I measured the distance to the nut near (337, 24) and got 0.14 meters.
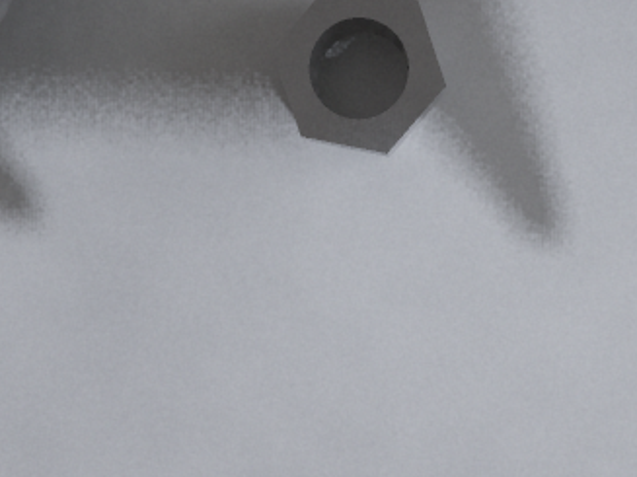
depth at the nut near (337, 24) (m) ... 0.14
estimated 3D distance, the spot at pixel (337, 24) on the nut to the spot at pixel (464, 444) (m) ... 0.073
